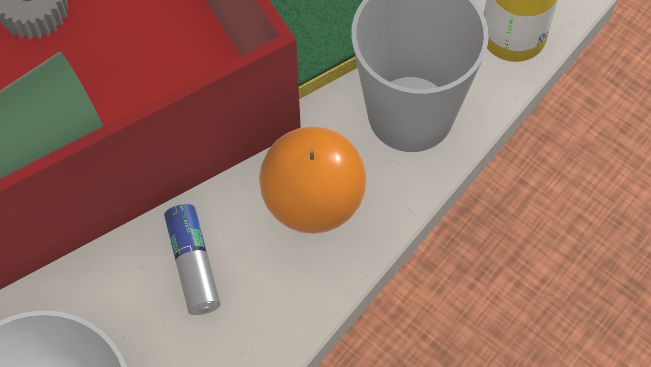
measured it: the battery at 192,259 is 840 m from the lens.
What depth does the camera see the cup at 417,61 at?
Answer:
Approximately 903 mm.
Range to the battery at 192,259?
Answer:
I think there's been a mix-up: it looks like 844 mm, not 840 m.
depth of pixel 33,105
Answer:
Approximately 830 mm.
